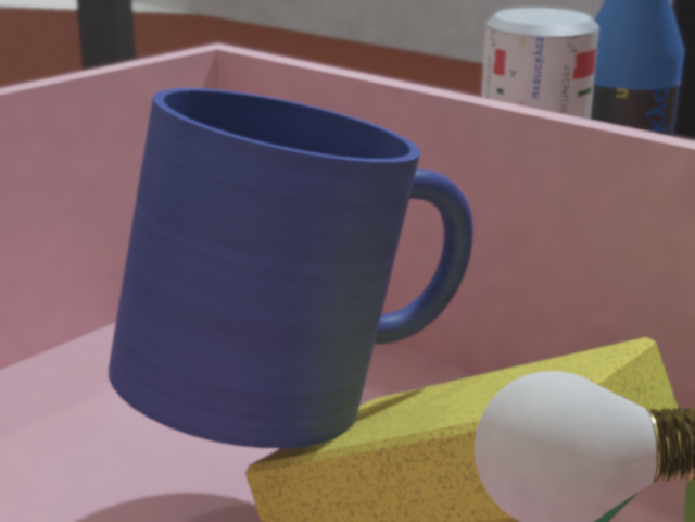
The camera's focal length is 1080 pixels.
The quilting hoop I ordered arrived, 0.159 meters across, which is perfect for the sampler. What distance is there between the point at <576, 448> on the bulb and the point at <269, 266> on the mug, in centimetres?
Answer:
Around 10.1 cm, point to point.
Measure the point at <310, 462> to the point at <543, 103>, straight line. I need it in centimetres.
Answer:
Roughly 25.4 cm.
